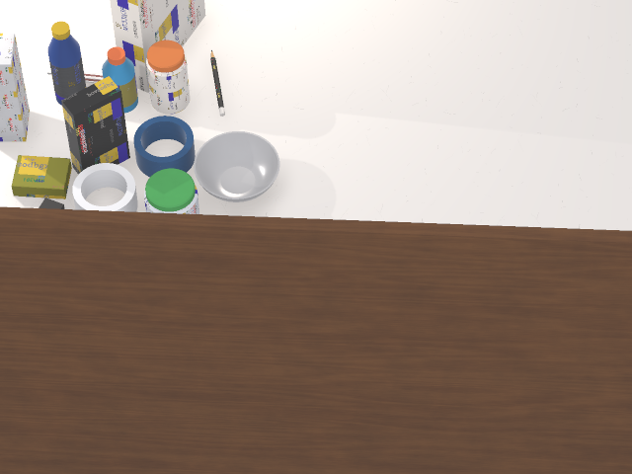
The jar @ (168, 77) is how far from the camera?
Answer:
3.5 m.
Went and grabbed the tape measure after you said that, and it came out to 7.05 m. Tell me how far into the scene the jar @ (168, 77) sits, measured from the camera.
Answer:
7.05 m.
